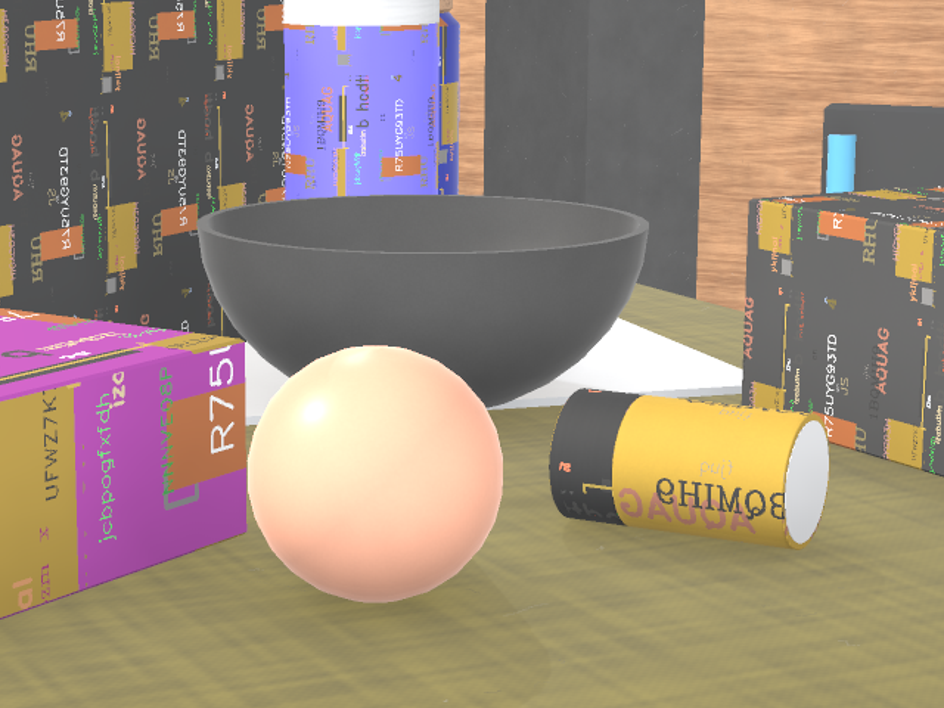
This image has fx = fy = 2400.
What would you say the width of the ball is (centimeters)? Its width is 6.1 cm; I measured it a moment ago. 6.1 cm
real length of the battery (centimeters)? ~7.5 cm
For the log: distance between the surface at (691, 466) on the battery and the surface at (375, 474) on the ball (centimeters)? ~11.3 cm
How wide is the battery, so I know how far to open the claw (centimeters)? ~3.6 cm
